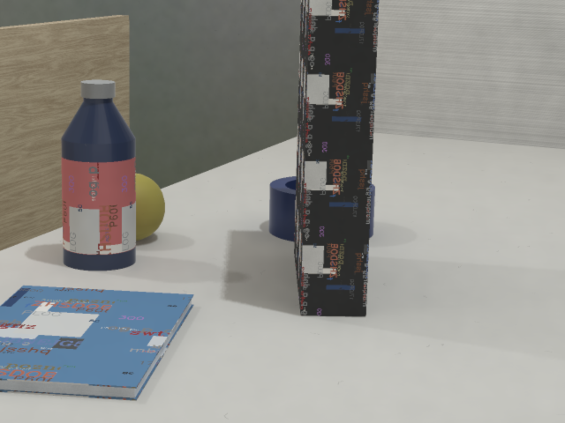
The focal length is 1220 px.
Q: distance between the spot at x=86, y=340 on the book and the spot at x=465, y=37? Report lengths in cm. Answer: 106.8
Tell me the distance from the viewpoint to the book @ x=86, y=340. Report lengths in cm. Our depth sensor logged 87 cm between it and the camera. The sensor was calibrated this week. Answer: 87
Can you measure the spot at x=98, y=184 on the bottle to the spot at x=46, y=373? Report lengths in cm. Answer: 29.1
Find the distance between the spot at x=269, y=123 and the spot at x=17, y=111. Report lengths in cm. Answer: 205.9
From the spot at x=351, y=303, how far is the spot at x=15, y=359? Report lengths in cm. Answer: 27.5
